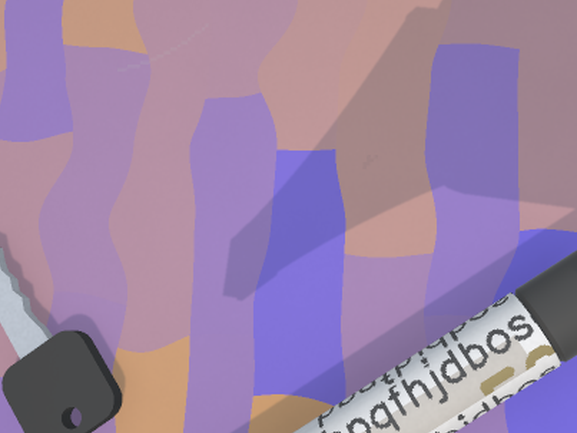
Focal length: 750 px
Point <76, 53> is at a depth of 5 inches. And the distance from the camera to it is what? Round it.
5 inches
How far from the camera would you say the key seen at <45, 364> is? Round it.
5 inches
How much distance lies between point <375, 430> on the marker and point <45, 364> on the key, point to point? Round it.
2 inches
